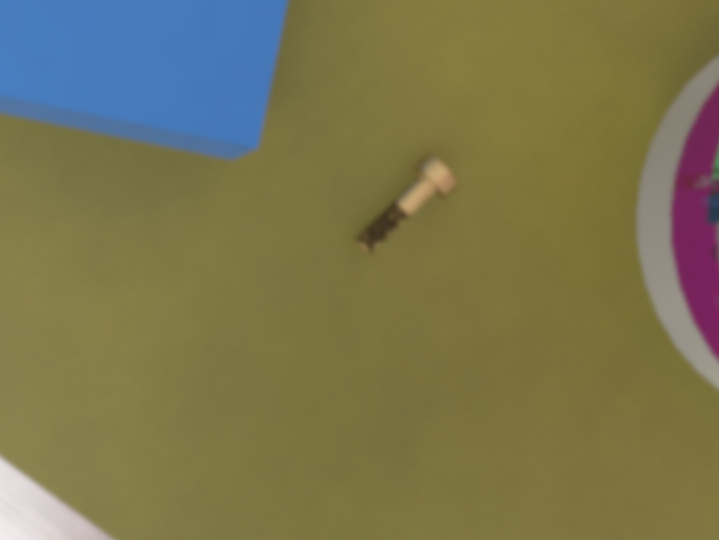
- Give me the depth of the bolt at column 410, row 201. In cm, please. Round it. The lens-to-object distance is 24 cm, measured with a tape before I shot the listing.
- 24 cm
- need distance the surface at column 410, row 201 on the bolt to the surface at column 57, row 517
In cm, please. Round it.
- About 7 cm
